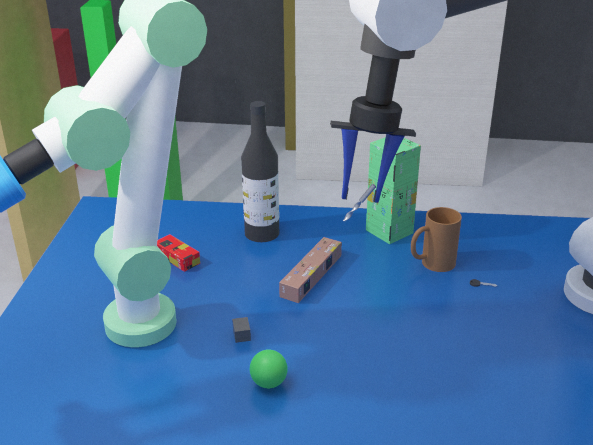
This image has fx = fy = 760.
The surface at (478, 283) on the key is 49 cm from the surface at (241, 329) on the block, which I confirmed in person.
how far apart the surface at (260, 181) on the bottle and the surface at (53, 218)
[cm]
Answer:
169.8 cm
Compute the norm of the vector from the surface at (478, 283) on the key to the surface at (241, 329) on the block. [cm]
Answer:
49 cm
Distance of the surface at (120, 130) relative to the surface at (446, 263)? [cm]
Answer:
72.8 cm
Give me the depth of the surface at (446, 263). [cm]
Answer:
154.5 cm
